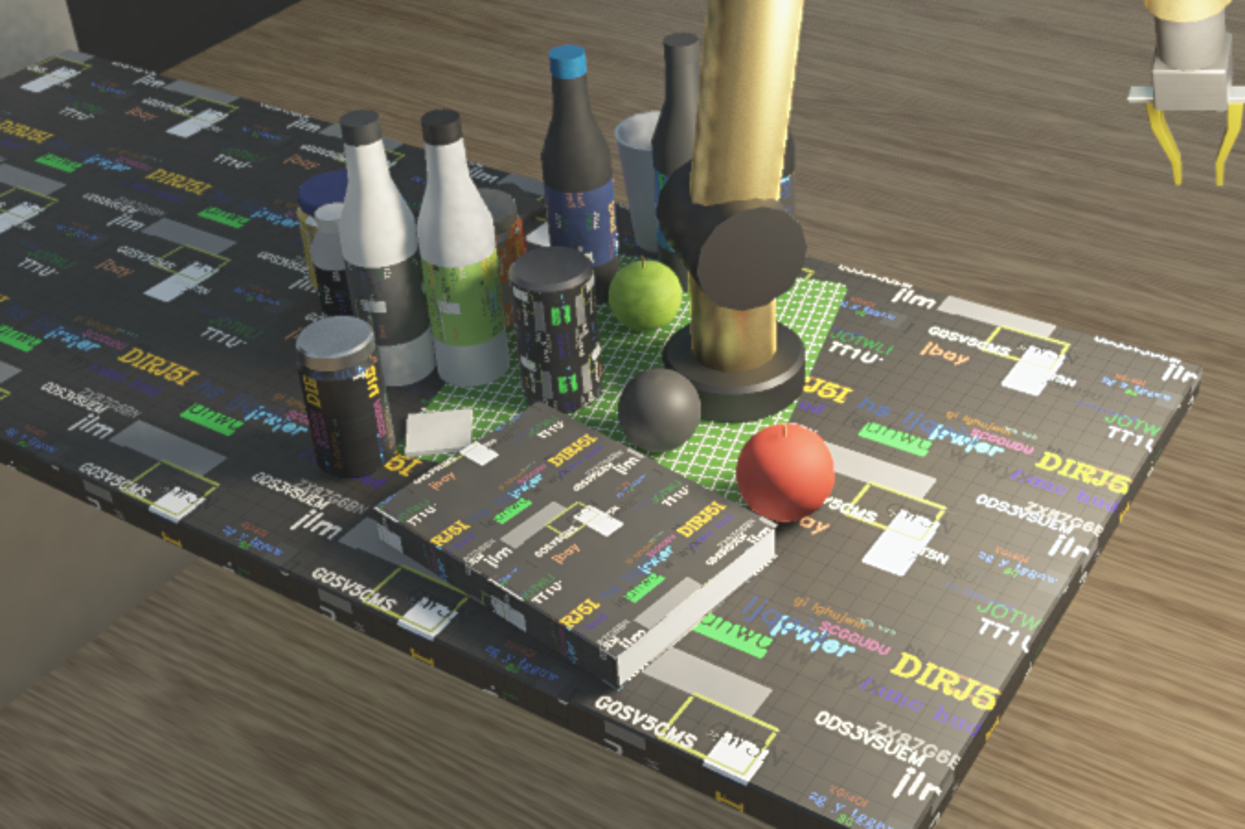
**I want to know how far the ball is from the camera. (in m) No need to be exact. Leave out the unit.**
1.2

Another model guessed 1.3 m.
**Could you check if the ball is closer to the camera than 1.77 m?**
Yep

